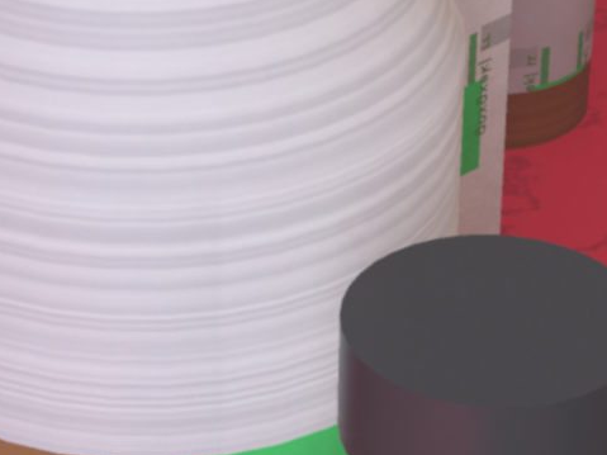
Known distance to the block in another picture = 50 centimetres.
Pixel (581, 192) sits 69 centimetres from the camera.
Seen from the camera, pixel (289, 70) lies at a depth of 33.9 centimetres.
